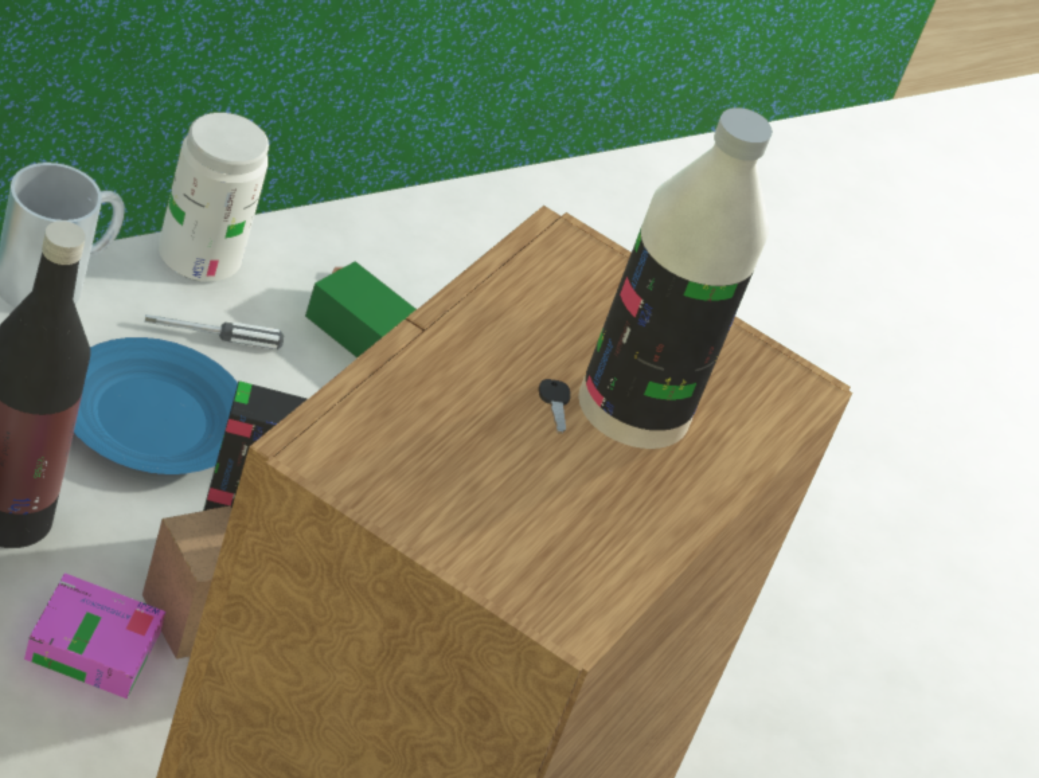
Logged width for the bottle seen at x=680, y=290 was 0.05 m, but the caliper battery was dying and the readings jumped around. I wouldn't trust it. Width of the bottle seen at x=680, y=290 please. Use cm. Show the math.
Distance ≈ 172.7 cm
Endpoints: (630, 254), (741, 299)
Size in the image = √((741 − 630)² + (299 − 254)²) = 120 px
Focal length ≈ 3030 px
Physical size = distance × size in the image ÷ focal length = 172.7 × 120 ÷ 3030 = 6.8 cm
